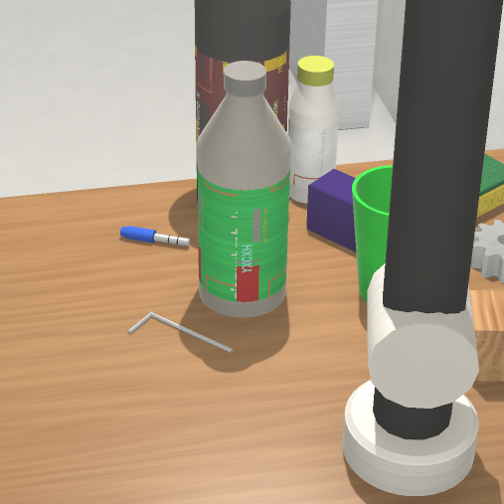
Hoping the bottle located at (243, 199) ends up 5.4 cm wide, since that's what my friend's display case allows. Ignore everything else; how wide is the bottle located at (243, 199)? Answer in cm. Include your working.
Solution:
Depth ≈ 92.1 cm
Endpoints: (198, 189), (288, 189)
Size in pixels = 288 − 198 = 90 px
Focal length ≈ 1280 px
Physical size = depth × size in pixels ÷ focal length = 92.1 × 90 ÷ 1280 = 6.5 cm
